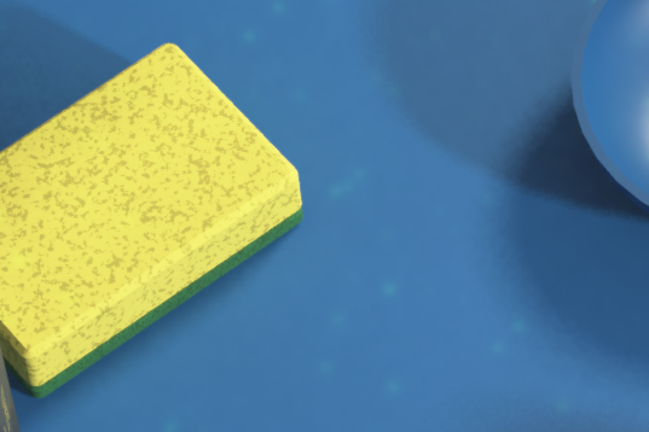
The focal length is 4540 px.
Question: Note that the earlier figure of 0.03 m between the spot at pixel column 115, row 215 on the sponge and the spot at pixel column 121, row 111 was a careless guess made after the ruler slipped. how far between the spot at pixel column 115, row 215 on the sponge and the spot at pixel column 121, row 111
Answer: 0.04 m

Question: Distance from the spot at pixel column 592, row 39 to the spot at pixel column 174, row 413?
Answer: 0.17 m

